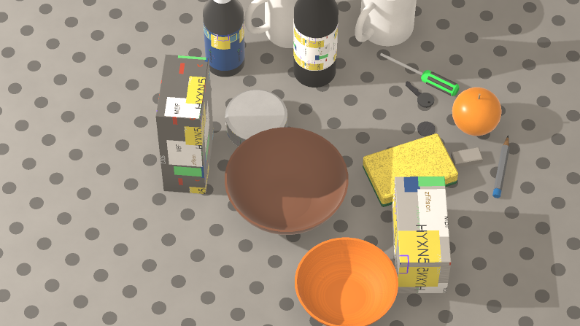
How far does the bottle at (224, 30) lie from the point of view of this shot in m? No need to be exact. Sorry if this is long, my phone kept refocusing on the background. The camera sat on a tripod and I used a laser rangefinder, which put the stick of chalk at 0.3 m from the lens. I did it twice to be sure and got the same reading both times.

2.4

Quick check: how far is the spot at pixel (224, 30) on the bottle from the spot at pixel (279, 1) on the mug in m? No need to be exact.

0.1

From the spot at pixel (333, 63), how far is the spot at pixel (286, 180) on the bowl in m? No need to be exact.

0.2

